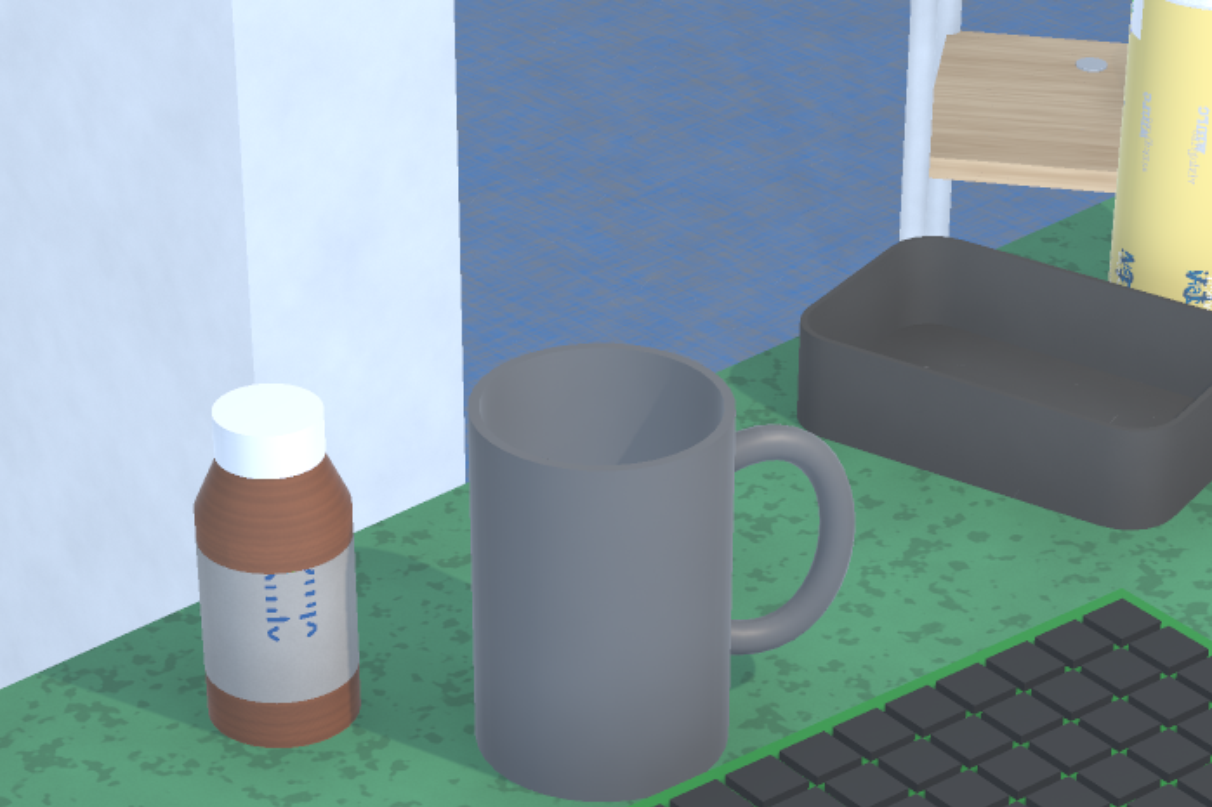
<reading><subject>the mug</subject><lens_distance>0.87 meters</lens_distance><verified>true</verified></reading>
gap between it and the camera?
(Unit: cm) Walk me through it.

Depth = 87.0 cm (your figure)
There's nothing to calculate: the depth is 87.0 cm.
